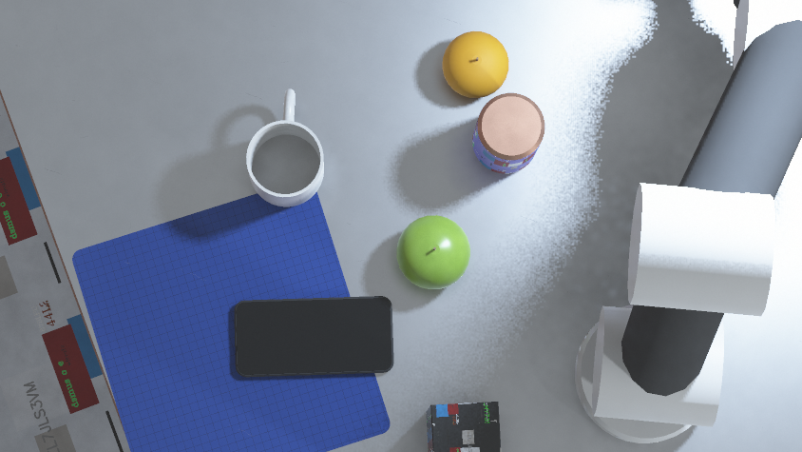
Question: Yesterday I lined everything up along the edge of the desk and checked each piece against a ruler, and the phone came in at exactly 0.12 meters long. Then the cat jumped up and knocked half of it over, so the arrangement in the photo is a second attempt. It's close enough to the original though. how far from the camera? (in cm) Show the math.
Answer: Actual span = 12.0 cm (as stated)
Edge pixels: (235, 339), (393, 334)
Apparent span = sqrt((393 - 235)^2 + (339 - 334)^2) = 158 px
Focal length ≈ 3140 px
Depth = focal length * actual span / apparent span = 3140 * 12.0 / 158 = 238.5 cm
